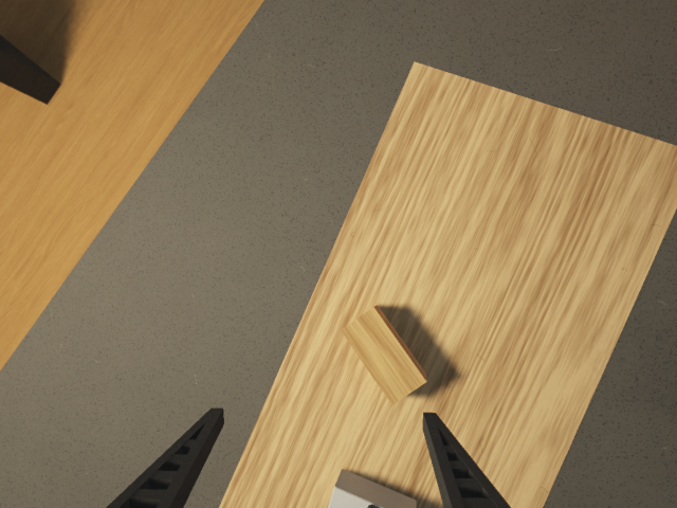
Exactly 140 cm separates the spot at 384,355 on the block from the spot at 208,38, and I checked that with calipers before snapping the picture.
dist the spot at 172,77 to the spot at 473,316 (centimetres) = 140
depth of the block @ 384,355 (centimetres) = 35
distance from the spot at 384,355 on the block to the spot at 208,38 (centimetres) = 140
